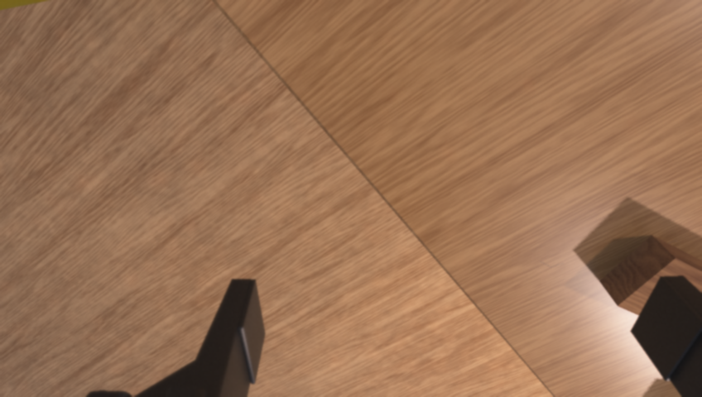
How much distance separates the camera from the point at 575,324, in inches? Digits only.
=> 10.5
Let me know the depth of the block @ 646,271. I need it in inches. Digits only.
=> 8.7
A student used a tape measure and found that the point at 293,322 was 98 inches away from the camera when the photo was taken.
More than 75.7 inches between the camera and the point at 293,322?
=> yes
